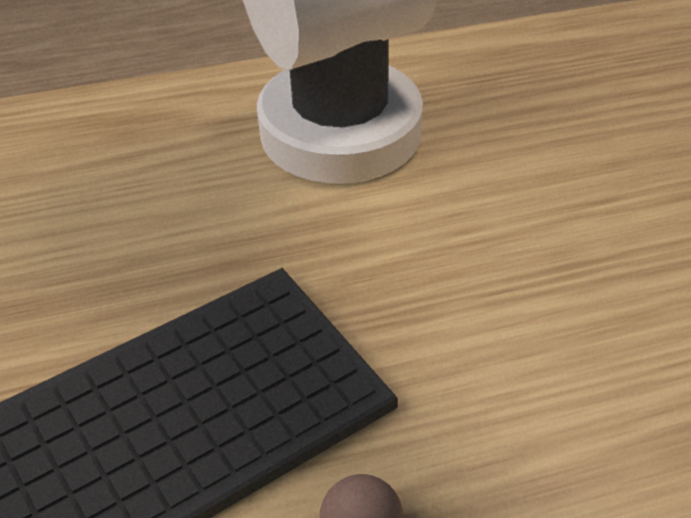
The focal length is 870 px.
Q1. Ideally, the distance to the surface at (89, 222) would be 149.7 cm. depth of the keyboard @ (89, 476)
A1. Approx. 46.5 cm.

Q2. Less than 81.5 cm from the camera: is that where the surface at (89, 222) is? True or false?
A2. True.

